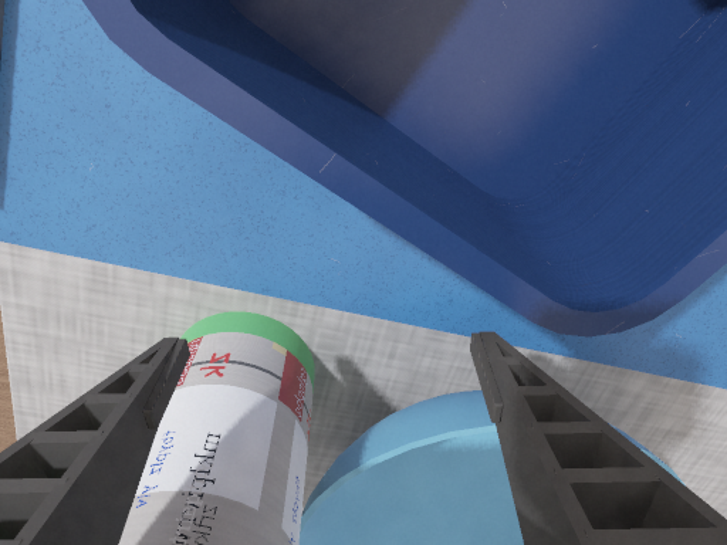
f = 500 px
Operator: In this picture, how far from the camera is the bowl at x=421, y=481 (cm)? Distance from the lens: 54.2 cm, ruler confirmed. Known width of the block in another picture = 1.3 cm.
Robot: 54.2 cm.
